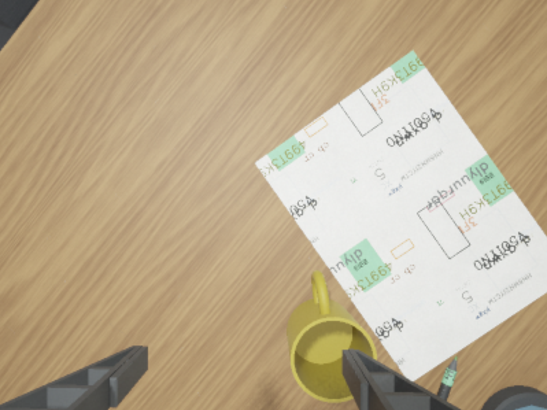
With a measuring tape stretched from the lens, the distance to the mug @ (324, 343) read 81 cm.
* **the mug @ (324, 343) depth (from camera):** 81 cm
